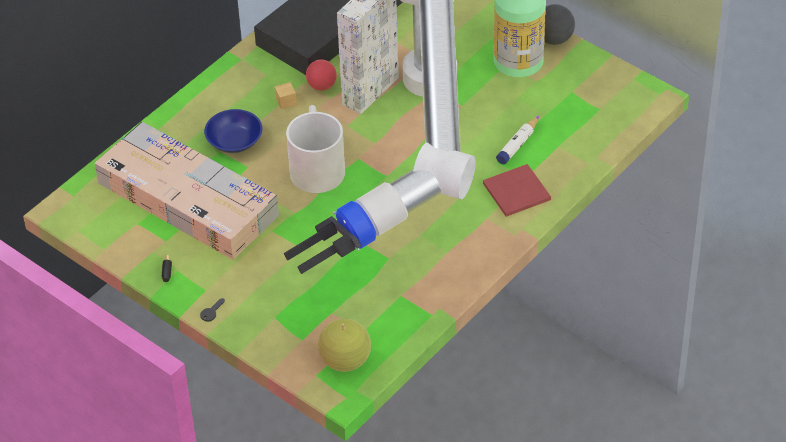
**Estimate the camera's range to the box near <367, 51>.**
about 2.98 m

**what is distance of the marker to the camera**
about 2.99 m

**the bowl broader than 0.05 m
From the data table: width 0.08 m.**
yes

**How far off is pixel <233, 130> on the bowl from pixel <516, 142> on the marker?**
about 0.4 m

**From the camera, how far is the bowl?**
about 3.12 m

